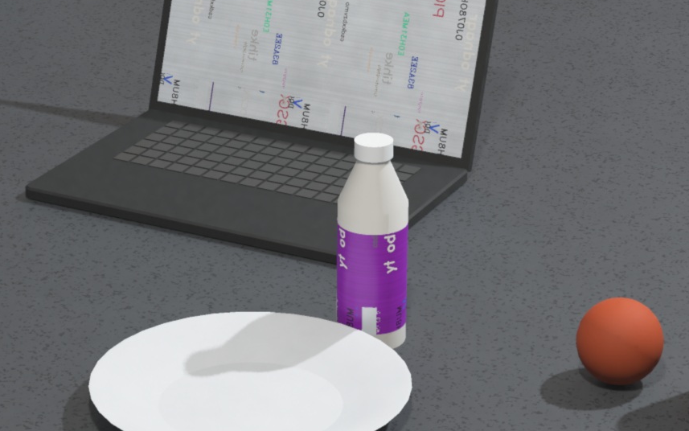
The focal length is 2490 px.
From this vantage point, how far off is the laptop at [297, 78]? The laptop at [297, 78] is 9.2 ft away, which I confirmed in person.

9.2 ft

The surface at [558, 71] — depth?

10 ft

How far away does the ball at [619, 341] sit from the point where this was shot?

7.3 ft

